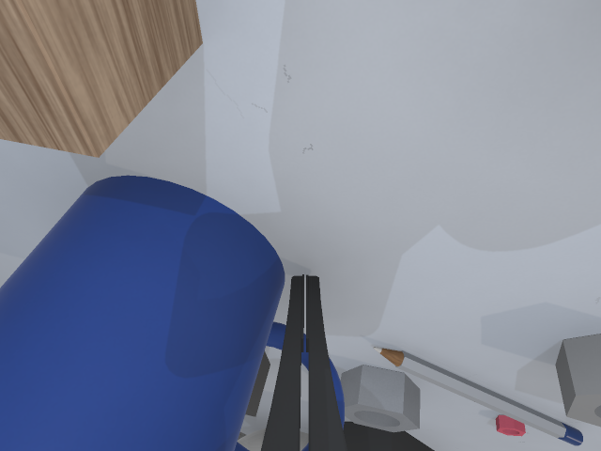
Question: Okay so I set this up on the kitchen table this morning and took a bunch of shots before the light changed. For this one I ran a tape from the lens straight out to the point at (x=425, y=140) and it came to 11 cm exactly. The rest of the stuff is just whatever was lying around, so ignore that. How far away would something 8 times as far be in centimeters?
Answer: 88 cm.

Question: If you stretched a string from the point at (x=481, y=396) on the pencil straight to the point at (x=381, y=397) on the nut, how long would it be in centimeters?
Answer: 5.9 cm.

